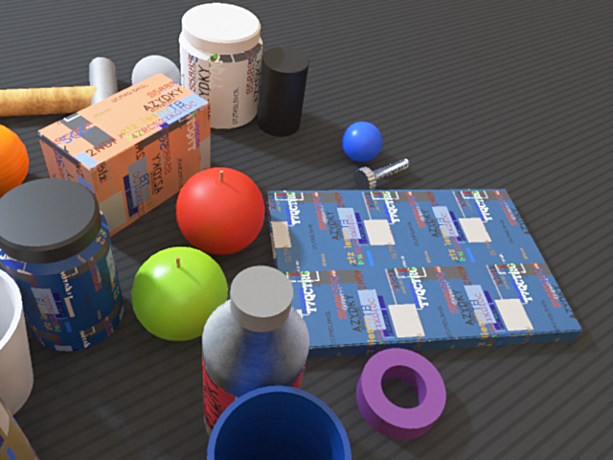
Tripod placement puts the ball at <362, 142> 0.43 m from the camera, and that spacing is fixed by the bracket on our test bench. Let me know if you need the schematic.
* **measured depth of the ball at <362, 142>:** 0.43 m.
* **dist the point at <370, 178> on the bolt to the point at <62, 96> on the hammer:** 0.25 m.
